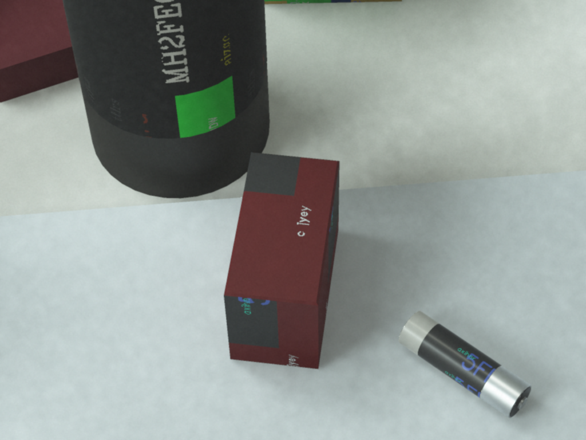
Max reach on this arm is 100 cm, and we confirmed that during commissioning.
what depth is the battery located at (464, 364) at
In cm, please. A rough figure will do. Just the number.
53

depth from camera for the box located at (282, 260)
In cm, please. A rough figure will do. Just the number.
52

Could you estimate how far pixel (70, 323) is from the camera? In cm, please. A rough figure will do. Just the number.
56

